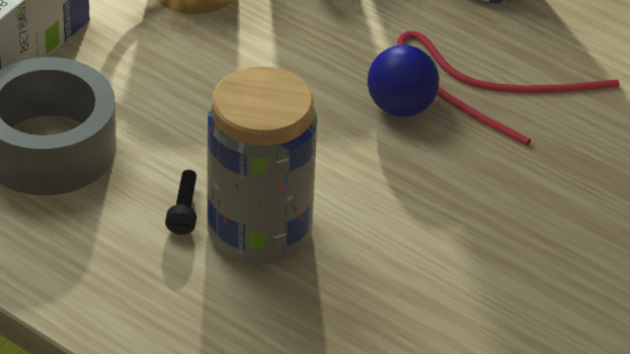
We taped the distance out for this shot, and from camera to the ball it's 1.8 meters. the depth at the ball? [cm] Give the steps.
Depth ≈ 180.0 cm, as given
So the depth is 180.0 cm.
